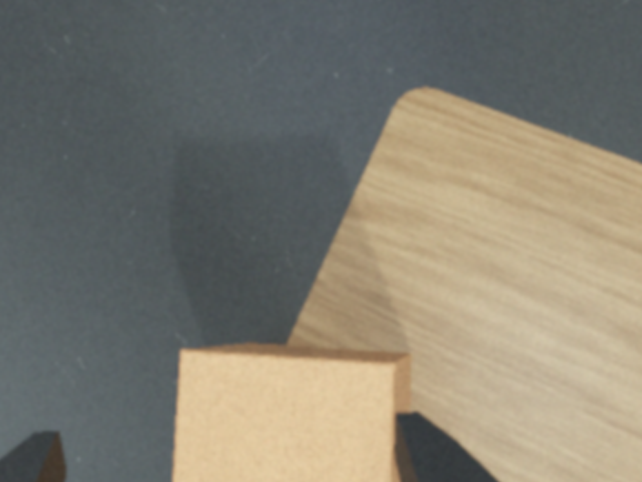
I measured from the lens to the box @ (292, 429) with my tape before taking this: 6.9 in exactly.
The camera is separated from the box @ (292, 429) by 6.9 in.
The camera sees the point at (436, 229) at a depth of 9.4 in.
